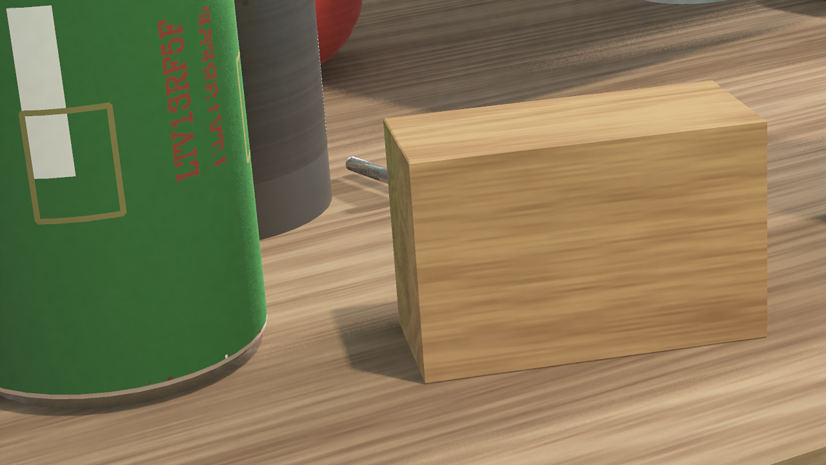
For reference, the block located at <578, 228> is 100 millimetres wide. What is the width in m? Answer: From what you told me, 0.1 meters.
